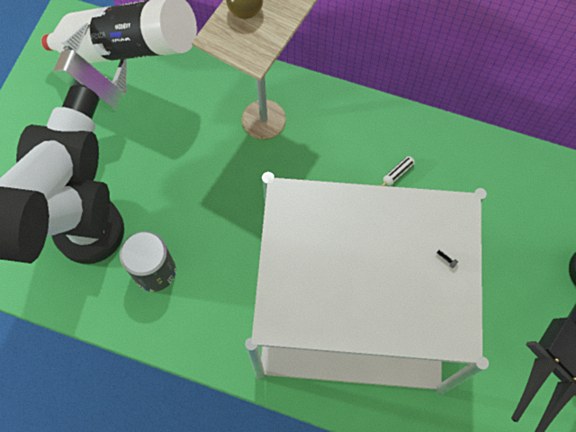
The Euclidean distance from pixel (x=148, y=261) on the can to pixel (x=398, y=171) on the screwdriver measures 0.47m.
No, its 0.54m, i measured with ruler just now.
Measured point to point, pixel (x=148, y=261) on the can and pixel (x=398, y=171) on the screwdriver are 0.54m apart.
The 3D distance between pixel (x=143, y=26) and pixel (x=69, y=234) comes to 0.4m.
